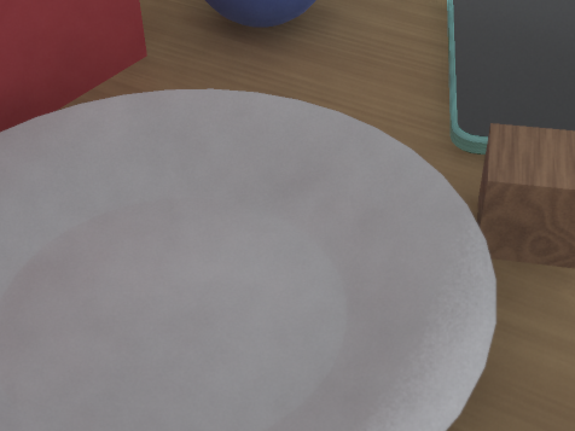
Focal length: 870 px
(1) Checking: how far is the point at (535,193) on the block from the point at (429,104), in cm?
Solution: about 10.1 centimeters
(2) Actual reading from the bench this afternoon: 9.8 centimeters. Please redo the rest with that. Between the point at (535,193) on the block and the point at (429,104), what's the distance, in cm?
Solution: 9.8 centimeters
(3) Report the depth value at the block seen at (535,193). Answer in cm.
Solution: about 26.1 centimeters
